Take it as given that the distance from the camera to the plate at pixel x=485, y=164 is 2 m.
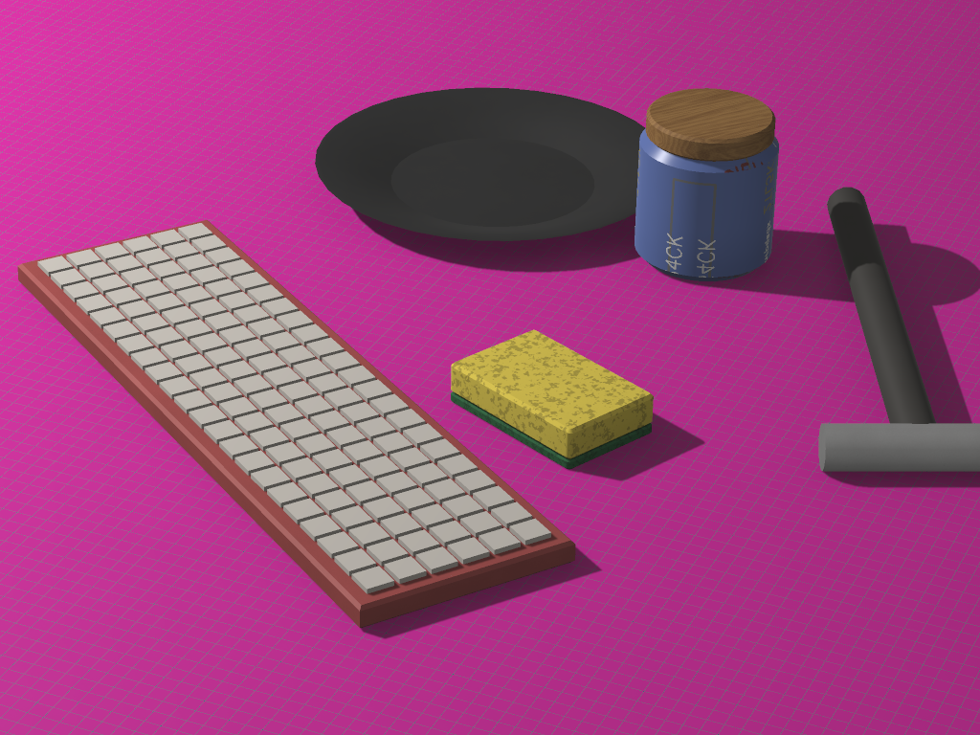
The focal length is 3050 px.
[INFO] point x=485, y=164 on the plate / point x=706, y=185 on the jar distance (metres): 0.2
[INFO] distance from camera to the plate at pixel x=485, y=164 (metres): 2
